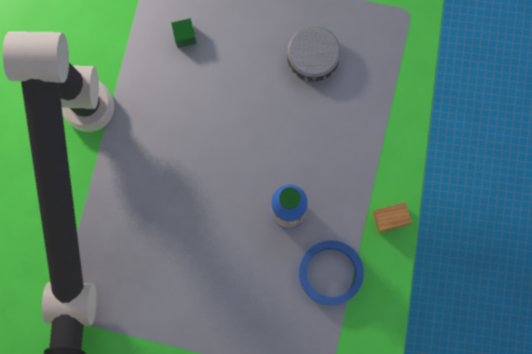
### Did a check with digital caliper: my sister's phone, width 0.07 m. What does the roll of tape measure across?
0.1 m

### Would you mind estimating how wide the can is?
0.08 m

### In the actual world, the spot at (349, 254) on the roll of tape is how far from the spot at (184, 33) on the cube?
0.44 m

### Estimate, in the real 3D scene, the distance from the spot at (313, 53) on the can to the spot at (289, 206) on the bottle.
0.29 m

